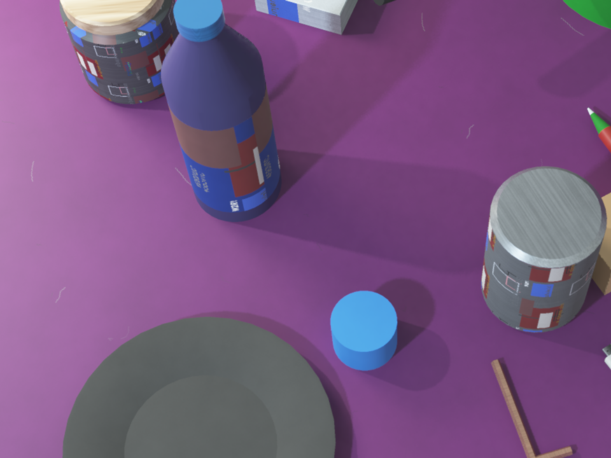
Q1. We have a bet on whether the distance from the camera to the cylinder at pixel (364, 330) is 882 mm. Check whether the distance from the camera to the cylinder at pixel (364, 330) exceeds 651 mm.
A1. yes

